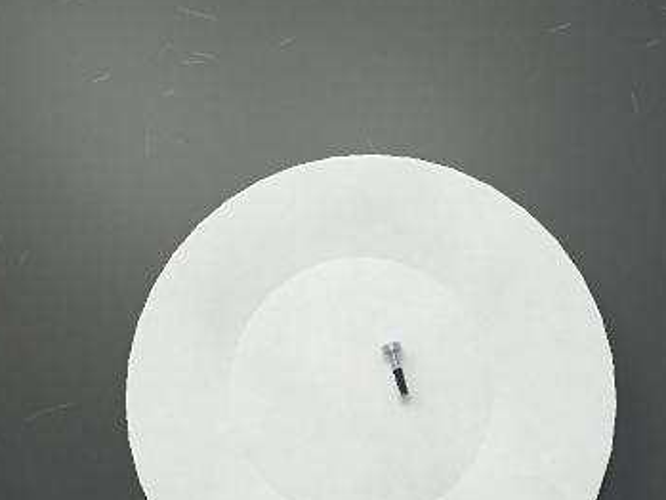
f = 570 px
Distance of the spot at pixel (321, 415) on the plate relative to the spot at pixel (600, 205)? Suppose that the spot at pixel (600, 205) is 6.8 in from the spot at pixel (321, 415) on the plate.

6.8 in

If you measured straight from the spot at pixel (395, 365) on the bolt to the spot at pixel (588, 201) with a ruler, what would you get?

5 in

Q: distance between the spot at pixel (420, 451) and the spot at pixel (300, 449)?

2.3 in

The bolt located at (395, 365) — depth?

10.7 in

